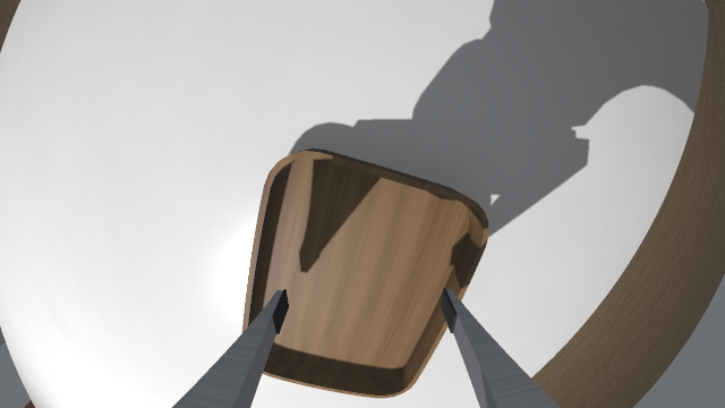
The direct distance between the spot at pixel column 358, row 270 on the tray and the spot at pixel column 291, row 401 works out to 5 in.
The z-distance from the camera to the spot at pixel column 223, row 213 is 5 in.
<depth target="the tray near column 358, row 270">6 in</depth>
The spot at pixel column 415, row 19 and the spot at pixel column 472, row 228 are 5 in apart.
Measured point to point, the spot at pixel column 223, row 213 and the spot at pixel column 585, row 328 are 77 in apart.
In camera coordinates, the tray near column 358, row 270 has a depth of 6 in.
